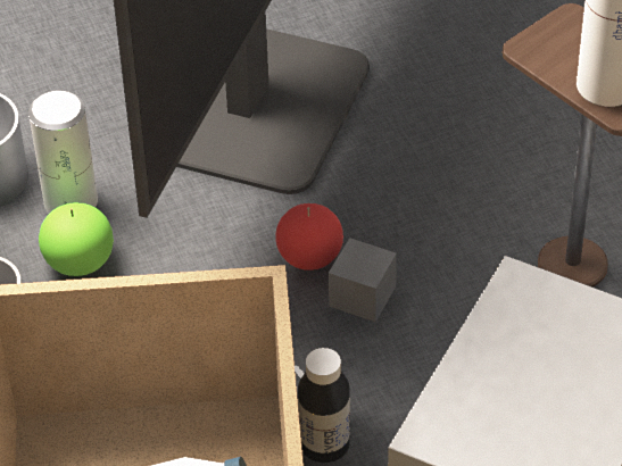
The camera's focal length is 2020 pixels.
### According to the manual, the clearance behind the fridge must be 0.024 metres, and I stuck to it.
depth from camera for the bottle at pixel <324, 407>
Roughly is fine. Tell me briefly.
The bottle at pixel <324, 407> sits 1.7 metres from the camera.

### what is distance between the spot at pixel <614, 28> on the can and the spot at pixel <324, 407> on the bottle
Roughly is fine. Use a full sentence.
Measured point to point, the spot at pixel <614, 28> on the can and the spot at pixel <324, 407> on the bottle are 0.4 metres apart.

